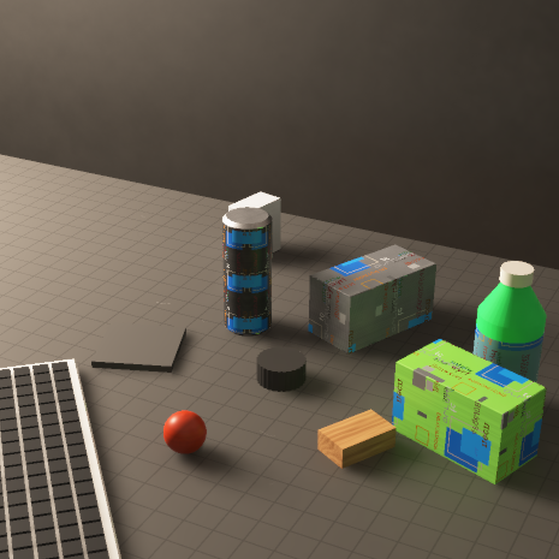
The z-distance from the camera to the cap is 111.5 cm.
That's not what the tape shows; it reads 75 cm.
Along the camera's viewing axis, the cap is 75 cm out.
